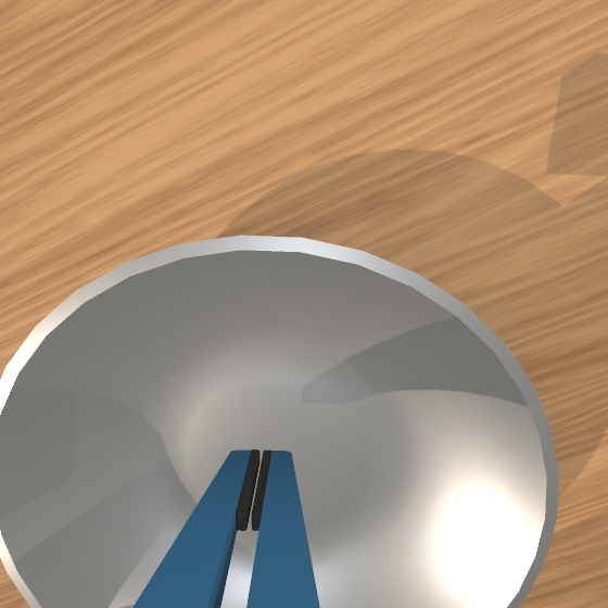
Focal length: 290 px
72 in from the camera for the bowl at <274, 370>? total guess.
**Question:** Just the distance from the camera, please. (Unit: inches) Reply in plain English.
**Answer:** Maybe 3.6 in.

